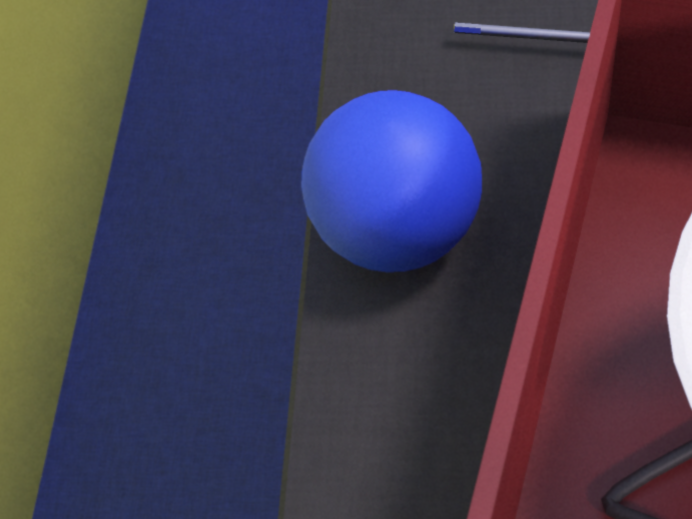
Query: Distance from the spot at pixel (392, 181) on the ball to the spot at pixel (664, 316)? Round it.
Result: 0.1 metres
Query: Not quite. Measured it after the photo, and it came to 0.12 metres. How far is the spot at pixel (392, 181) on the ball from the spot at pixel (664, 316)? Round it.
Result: 0.12 metres
